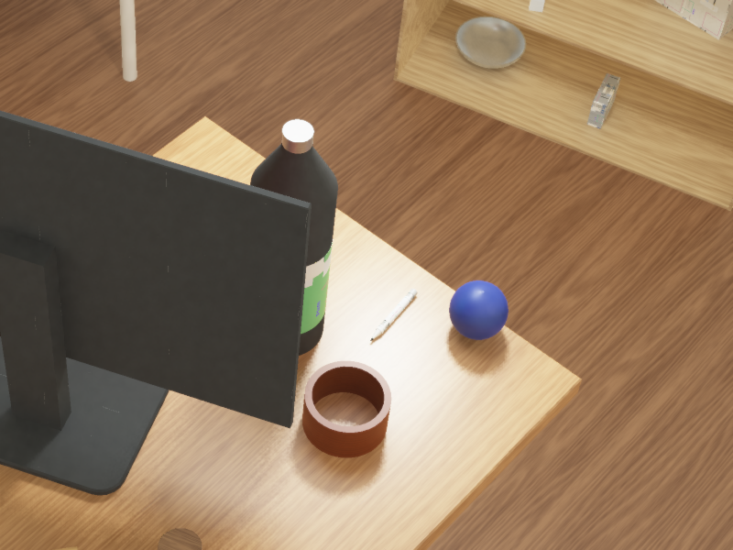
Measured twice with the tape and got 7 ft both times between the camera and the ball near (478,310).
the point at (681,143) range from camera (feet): 13
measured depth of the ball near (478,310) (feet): 7
